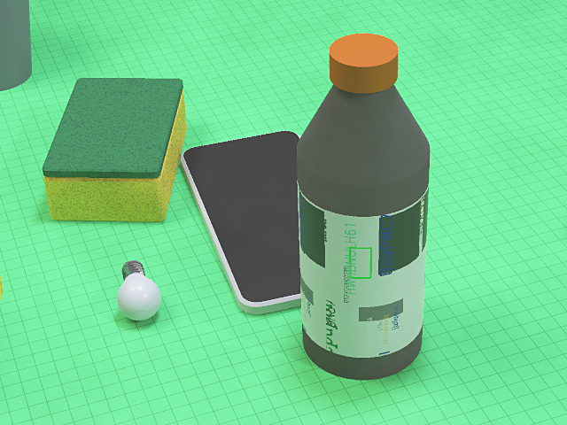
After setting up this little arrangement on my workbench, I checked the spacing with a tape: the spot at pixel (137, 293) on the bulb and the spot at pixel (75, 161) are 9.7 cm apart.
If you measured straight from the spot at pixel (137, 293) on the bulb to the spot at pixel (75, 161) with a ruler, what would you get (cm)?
9.7 cm

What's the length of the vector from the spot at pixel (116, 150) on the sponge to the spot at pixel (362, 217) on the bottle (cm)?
about 19 cm

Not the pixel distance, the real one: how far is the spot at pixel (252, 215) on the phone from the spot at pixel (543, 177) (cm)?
about 15.9 cm

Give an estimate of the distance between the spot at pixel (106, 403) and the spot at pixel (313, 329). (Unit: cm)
about 9.5 cm

